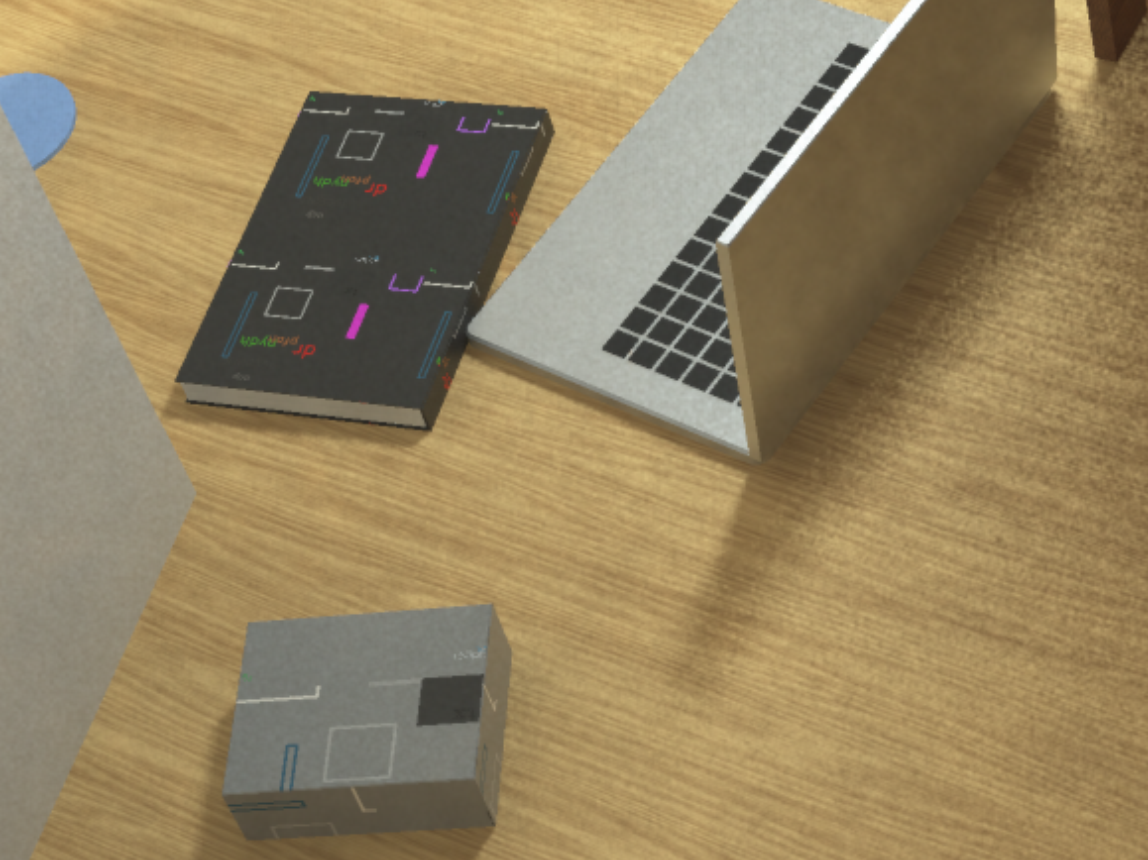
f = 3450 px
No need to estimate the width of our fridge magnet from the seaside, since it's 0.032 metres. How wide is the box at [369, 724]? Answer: Measured across, the box at [369, 724] comes to 0.14 metres.
